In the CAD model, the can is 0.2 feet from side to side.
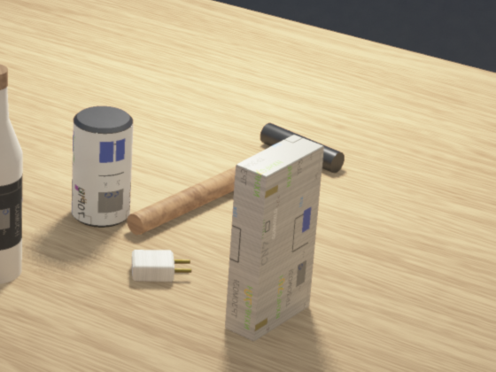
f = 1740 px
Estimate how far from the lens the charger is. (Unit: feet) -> 5.7 feet
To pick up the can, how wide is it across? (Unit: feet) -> 0.2 feet
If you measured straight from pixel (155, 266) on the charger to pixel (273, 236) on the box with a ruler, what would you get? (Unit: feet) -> 0.5 feet
